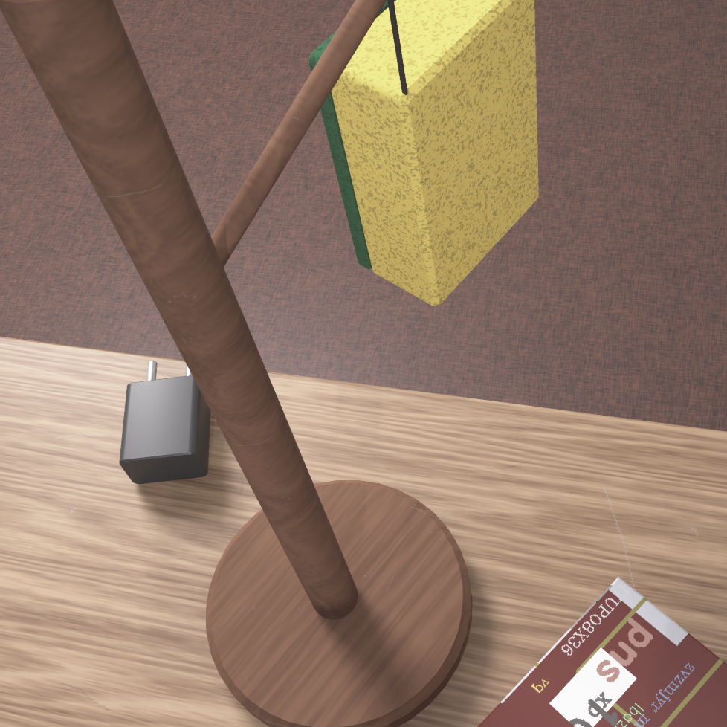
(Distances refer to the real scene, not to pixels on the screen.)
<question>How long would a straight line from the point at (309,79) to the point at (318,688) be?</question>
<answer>~0.243 m</answer>
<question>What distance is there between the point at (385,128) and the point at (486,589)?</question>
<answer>Straight line: 0.208 m.</answer>
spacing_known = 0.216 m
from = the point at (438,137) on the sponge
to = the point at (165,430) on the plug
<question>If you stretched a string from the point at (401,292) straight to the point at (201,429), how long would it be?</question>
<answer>It comes to 0.917 m.</answer>
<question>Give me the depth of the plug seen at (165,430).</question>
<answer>The depth is 0.47 m.</answer>
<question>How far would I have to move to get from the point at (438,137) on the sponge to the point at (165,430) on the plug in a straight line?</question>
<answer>It's 0.216 m.</answer>
